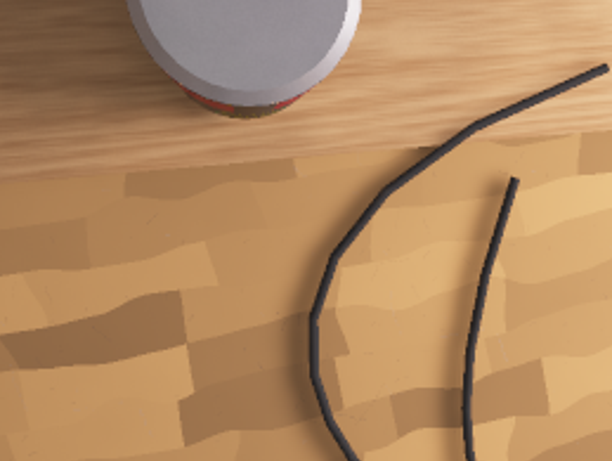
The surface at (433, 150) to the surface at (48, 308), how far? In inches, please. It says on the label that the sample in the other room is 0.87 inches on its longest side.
Straight line: 7 inches.
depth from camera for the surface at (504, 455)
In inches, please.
Estimated at 15.6 inches.
